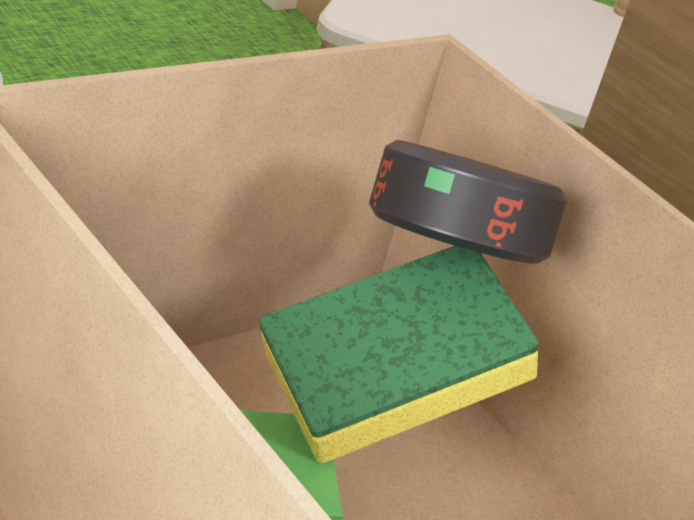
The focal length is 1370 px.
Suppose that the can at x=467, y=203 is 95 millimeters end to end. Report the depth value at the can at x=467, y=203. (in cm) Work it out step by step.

True size = 9.5 cm (your figure)
Edges: (376, 176), (557, 230)
Size in the image = sqrt((557 - 376)**2 + (230 - 176)**2) = 189 px
Depth = focal length * true size / size in the image = 1370 * 9.5 / 189 = 68.9 cm
